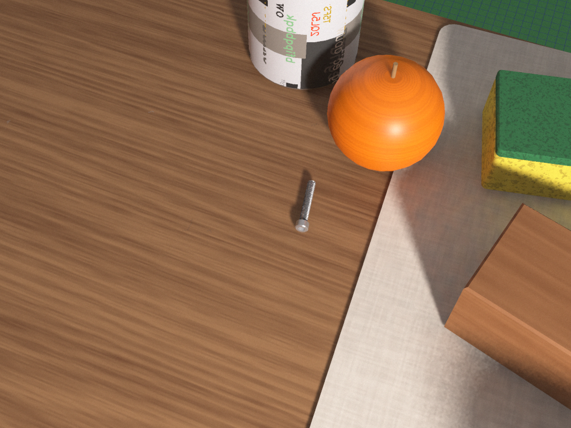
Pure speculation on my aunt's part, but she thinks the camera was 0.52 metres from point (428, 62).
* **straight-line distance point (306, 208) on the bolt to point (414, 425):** 0.135 metres
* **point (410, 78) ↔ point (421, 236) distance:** 0.091 metres
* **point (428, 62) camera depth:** 0.488 metres
